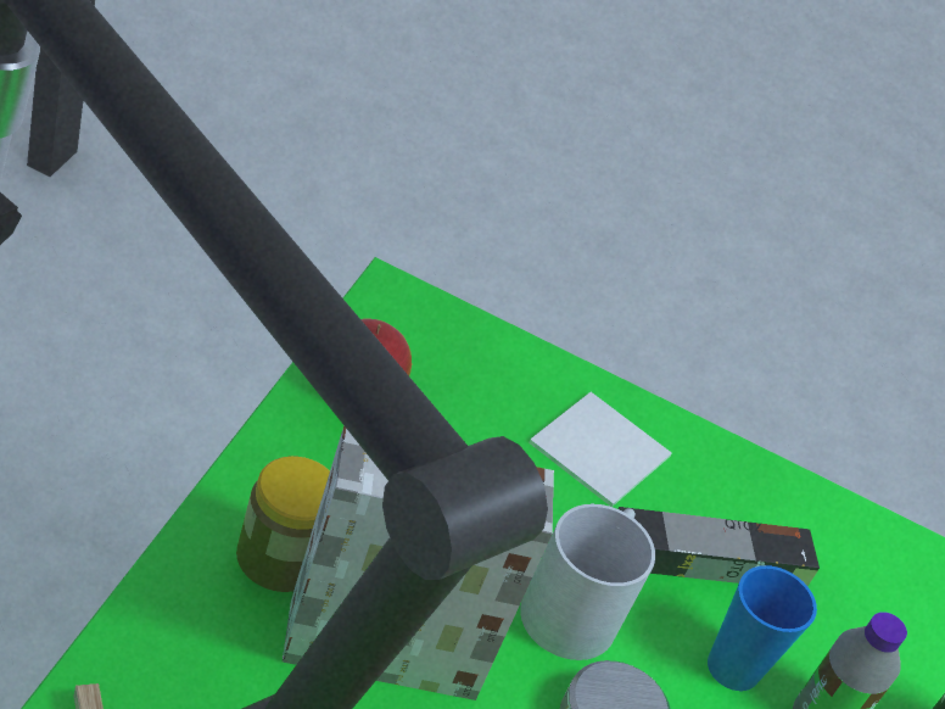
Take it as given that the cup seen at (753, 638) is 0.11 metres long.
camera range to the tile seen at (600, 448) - 1.7 metres
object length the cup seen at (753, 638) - 0.11 metres
